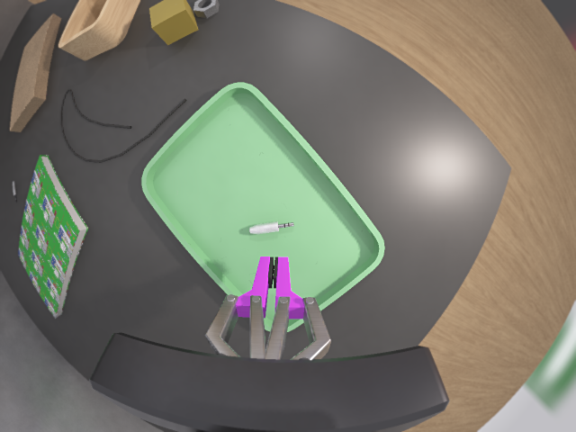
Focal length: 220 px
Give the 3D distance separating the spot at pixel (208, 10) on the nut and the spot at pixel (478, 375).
255.8cm

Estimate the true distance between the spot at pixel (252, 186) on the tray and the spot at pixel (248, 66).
It's about 12cm.

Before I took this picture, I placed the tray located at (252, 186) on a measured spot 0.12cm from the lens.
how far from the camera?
I think there's been a mix-up: it looks like 19.5cm, not 0.12cm.

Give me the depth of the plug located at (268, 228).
I'd estimate 19.1cm.

